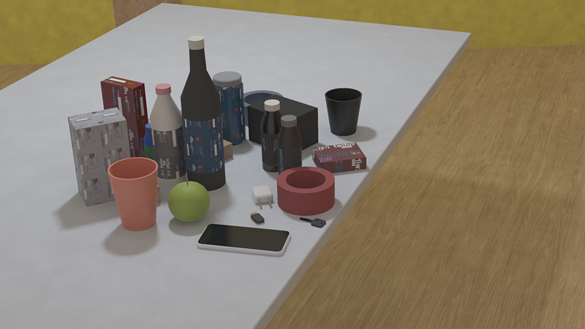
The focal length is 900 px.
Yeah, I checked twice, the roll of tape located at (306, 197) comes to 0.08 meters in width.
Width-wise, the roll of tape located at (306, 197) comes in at 0.08 meters.
